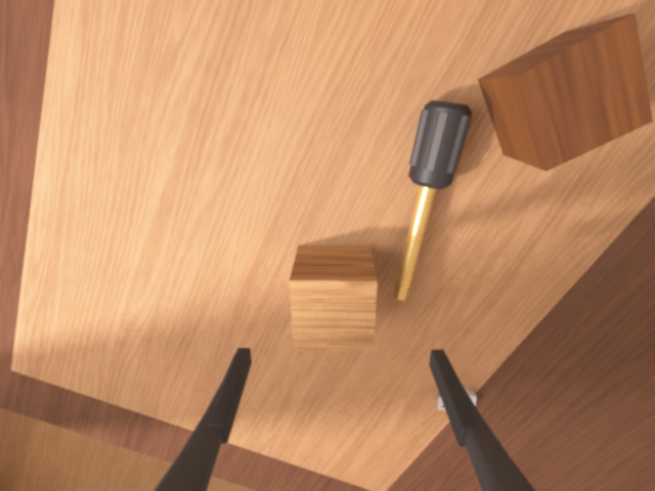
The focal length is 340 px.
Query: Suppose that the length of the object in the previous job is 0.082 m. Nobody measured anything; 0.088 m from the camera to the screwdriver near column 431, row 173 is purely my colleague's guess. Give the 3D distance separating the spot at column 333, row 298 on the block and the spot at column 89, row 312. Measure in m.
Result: 0.193 m
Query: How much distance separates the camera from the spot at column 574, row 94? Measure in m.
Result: 0.144 m
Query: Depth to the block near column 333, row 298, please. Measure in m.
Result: 0.187 m
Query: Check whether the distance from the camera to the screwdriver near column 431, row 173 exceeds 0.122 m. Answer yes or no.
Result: yes
